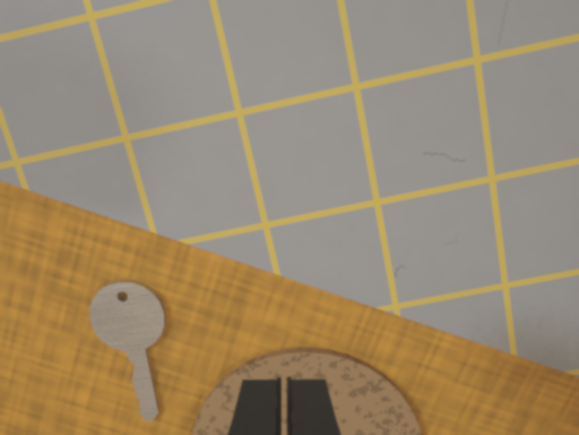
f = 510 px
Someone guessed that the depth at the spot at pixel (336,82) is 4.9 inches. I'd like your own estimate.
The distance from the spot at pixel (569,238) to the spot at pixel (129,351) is 6.5 inches.
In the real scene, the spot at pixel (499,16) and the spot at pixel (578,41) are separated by 1.1 inches, point to point.
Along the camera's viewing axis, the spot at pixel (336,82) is 6.7 inches out.
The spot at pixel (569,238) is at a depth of 7.1 inches.
